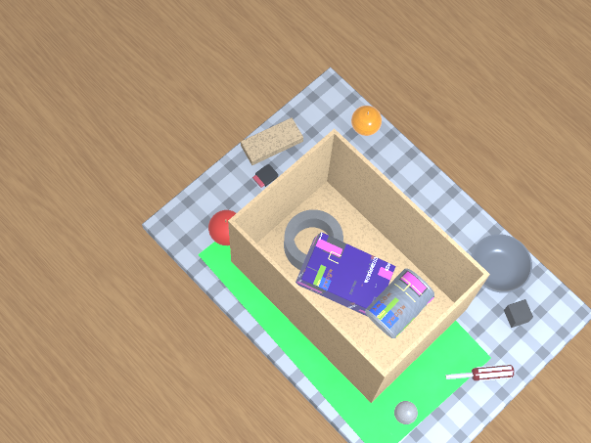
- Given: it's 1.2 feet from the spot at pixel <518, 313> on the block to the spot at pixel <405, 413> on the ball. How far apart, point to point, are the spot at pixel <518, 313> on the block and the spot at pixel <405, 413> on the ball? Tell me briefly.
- You said it's 1.2 feet.
